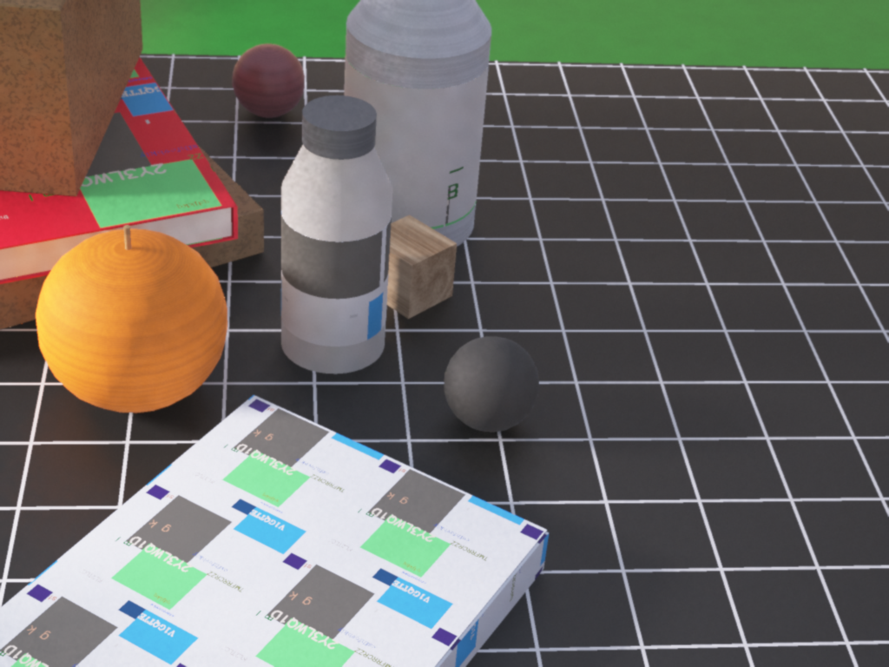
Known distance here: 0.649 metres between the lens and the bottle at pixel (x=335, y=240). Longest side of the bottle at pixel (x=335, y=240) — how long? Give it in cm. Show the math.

Distance from the camera ≈ 64.9 cm (as stated)
Endpoints: (336, 95), (336, 373)
Span in pixels = 373 - 95 = 278 px
Focal length ≈ 1530 px
Actual span = distance from the camera · span in pixels / focal length = 64.9 · 278 / 1530 = 11.8 cm
